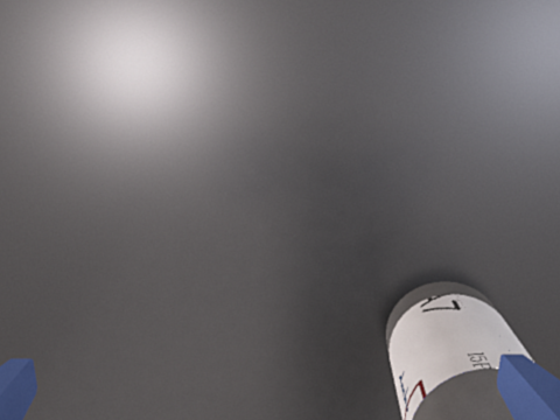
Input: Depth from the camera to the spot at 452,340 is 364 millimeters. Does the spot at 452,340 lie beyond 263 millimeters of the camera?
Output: yes
